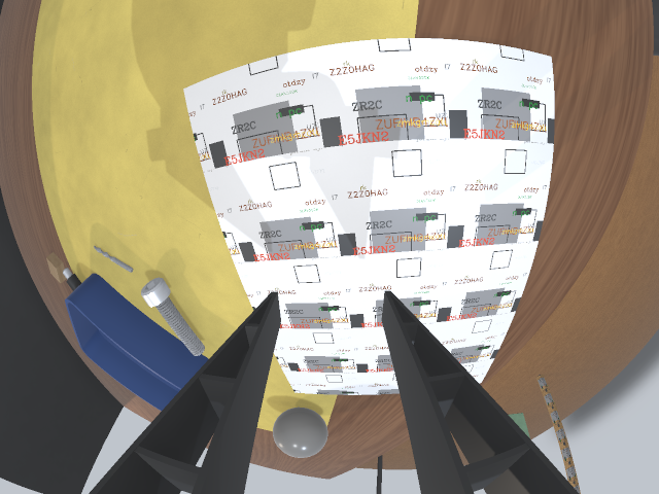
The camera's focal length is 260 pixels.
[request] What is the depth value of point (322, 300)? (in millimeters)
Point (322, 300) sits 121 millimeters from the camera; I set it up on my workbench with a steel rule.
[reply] 121 millimeters
